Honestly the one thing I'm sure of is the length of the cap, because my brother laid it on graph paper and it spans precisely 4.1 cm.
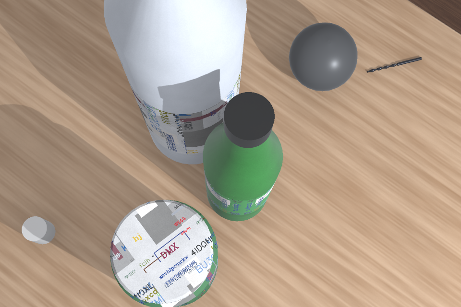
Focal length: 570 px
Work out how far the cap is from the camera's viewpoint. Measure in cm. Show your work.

True size ≈ 4.1 cm (as stated)
Endpoints: (23, 223), (52, 237)
Size in the image = sqrt((52 - 23)^2 + (237 - 223)^2) = 32 px
Distance from the camera = focal length * true size / size in the image = 570 * 4.1 / 32 = 73.0 cm
